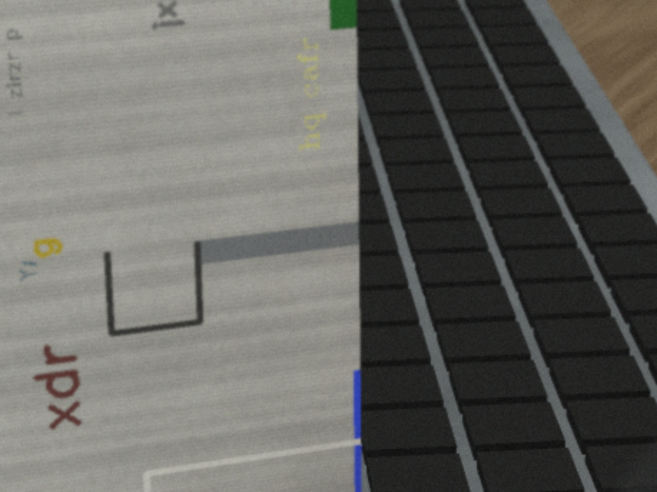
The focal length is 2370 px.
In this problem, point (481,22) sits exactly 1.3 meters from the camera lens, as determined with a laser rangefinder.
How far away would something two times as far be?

2.6 meters

